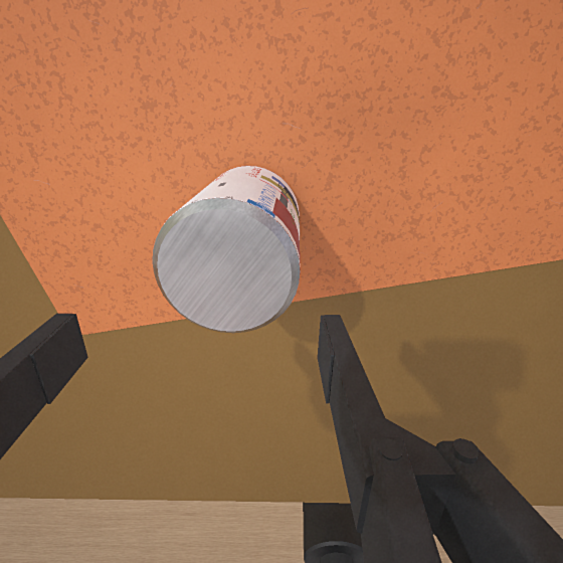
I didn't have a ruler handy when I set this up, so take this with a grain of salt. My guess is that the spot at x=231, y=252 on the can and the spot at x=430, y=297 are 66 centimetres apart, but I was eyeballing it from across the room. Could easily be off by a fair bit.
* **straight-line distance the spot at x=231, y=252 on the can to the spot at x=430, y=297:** 20 centimetres.
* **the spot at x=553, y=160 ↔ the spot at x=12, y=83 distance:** 38 centimetres.
